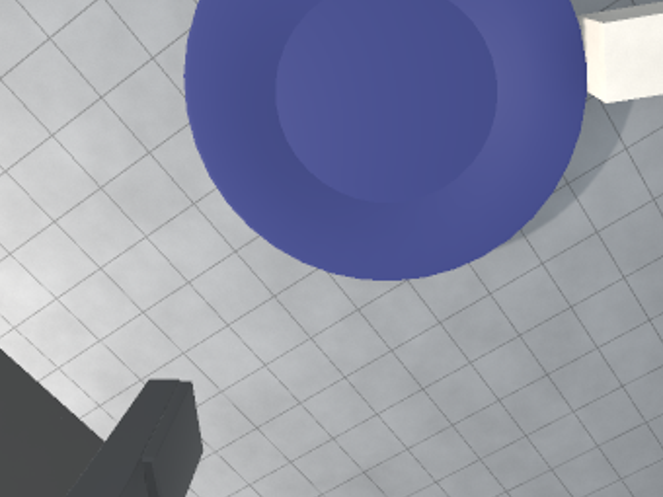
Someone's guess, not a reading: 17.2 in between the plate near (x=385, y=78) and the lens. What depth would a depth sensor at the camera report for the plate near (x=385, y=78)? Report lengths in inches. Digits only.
14.3
